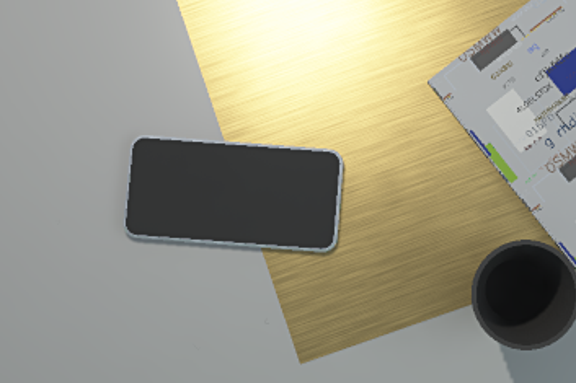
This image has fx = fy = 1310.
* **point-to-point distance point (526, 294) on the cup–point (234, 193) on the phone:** 21 cm
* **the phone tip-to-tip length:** 14.4 cm
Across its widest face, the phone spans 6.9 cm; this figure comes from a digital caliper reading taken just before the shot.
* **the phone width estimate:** 6.9 cm
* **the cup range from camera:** 89.4 cm
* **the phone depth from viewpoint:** 89.5 cm
